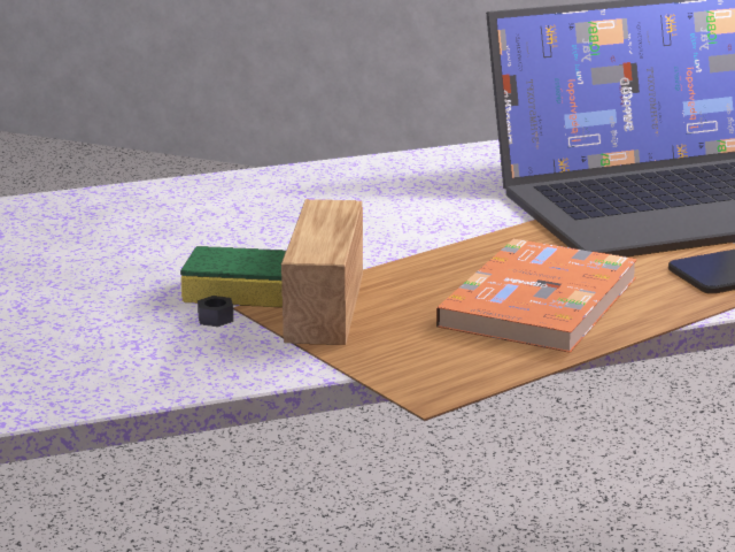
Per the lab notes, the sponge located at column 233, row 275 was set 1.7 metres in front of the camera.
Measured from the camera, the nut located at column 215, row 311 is 1.66 metres away.
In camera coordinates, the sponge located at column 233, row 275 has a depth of 1.7 metres.
